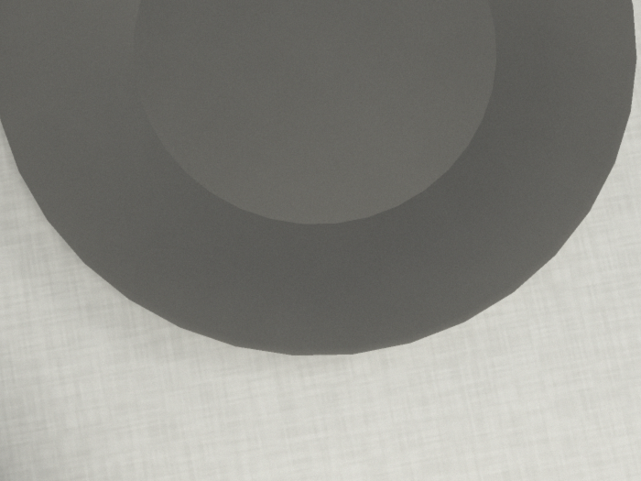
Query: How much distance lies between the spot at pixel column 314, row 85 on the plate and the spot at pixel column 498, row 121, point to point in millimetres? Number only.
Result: 73
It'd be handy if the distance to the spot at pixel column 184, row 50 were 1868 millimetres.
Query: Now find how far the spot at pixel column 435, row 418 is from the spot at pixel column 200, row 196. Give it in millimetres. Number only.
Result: 122
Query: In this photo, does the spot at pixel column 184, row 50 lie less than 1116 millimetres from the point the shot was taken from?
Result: Yes.
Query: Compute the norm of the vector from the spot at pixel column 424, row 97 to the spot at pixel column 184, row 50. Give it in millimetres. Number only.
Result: 95
